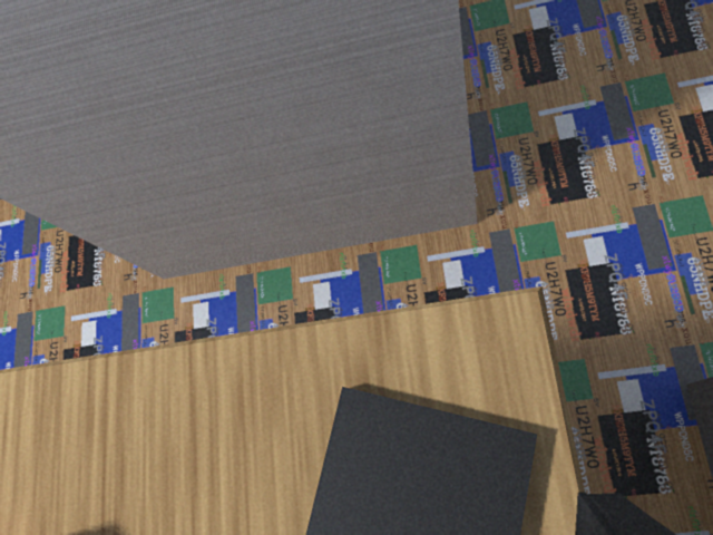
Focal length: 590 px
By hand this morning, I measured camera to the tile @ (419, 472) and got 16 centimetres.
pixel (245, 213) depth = 85 centimetres.
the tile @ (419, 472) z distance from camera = 16 centimetres.
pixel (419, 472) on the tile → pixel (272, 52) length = 45 centimetres.
